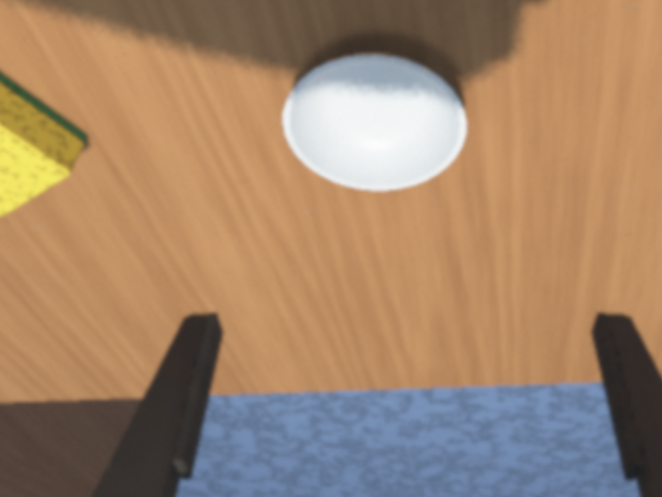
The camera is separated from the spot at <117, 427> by 1911 mm.
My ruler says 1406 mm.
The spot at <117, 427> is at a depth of 1406 mm.
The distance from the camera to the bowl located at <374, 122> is 276 mm.
